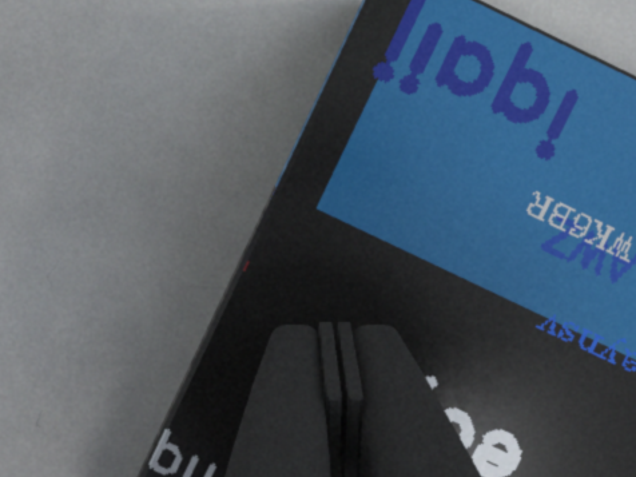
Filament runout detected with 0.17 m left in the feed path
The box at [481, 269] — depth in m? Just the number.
0.11
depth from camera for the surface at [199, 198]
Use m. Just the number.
0.14
